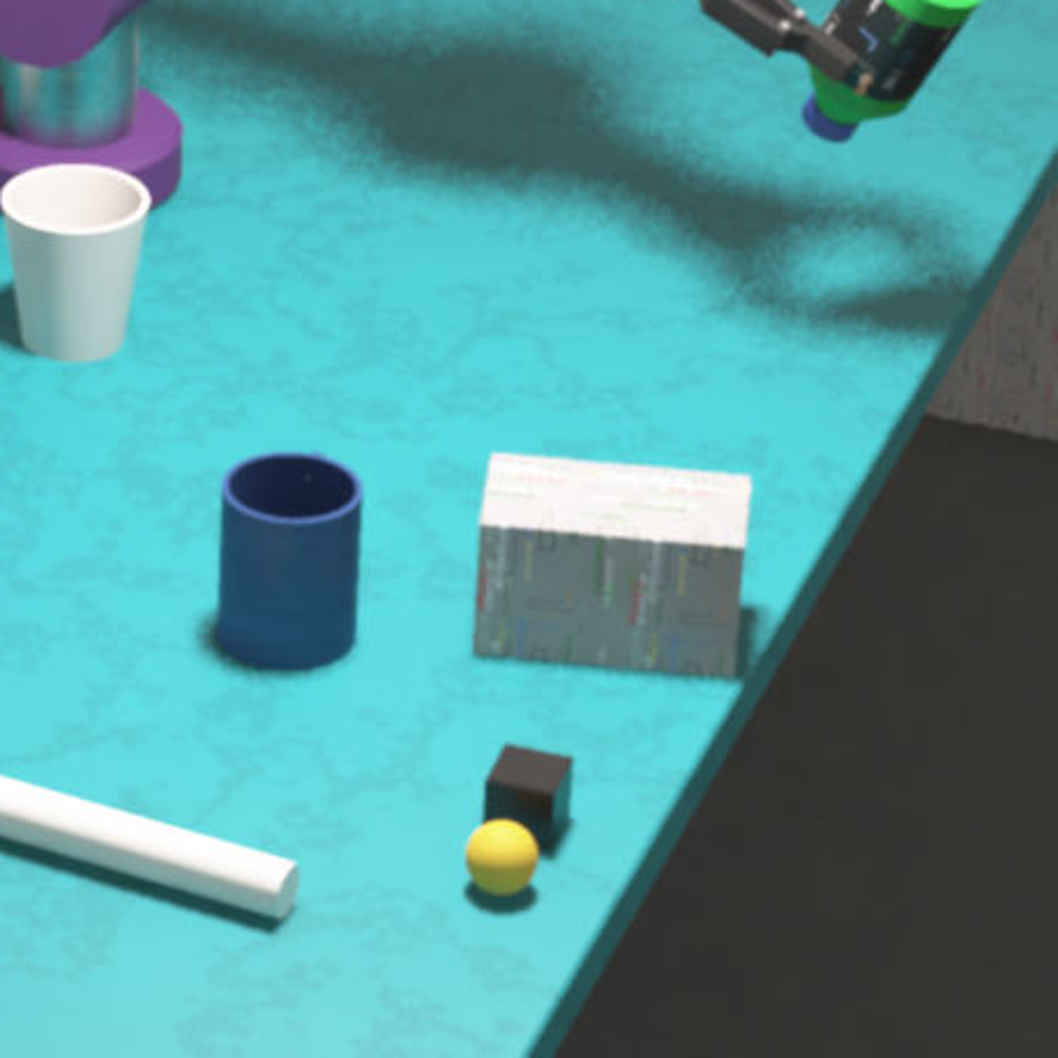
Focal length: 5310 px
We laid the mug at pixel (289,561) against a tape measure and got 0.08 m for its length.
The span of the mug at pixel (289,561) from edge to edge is 0.05 m.
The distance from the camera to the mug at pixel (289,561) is 1.9 m.
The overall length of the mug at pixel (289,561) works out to 0.08 m.
